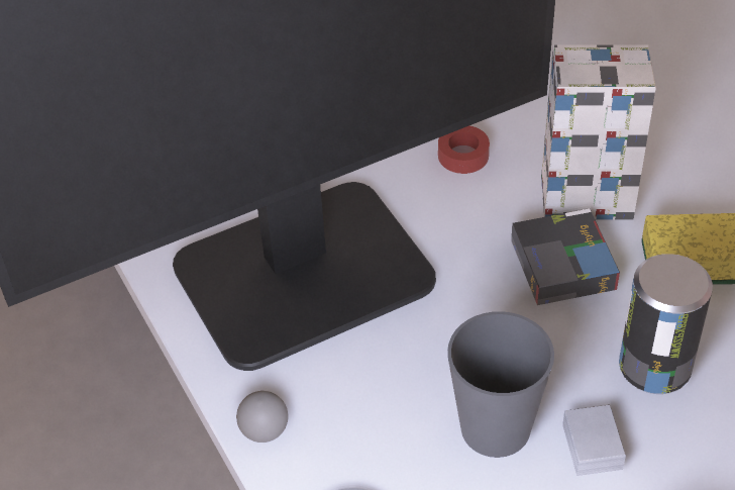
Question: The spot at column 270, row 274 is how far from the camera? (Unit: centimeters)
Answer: about 126.4 centimetres

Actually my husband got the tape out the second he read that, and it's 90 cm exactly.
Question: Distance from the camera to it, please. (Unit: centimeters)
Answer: 90 centimetres

